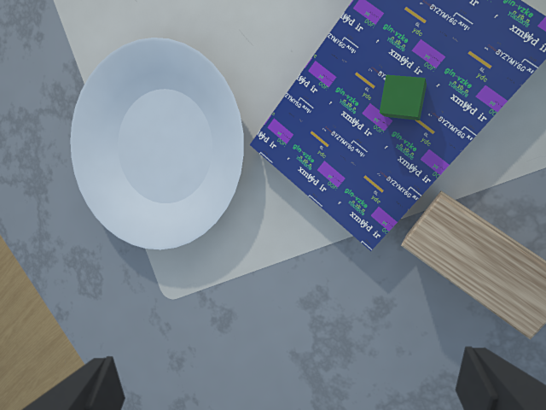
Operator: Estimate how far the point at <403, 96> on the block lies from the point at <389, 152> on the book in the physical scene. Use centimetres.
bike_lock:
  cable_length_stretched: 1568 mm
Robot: 4.4cm.
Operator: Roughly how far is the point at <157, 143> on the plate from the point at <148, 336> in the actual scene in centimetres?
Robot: 19.3cm.
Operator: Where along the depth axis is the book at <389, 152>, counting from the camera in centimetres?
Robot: 30.8cm.
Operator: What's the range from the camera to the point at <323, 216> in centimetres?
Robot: 35.2cm.
